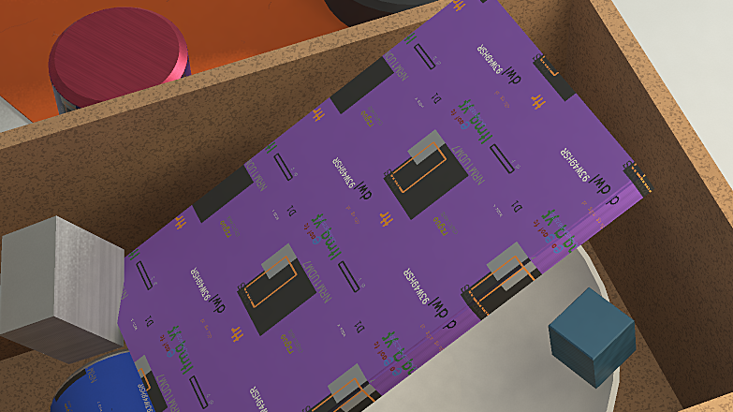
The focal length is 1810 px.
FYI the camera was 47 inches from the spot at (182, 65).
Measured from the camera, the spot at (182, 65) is 47 inches away.
